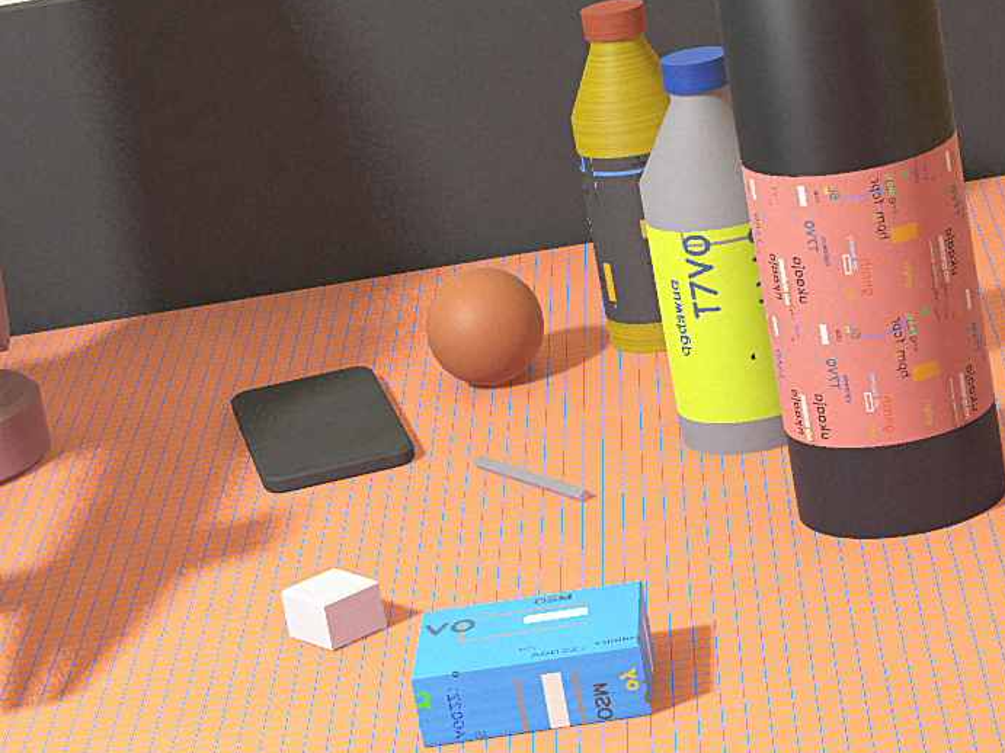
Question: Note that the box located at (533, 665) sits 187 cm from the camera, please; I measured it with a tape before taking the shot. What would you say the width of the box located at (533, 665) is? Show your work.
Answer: Distance = 187.0 cm (from the question)
Edges: (412, 682), (652, 646)
Apparent span = √((652 - 412)² + (682 - 646)²) = 243 px
Focal length ≈ 3870 px
Actual span = distance × apparent span / focal length = 187.0 × 243 / 3870 = 11.7 cm
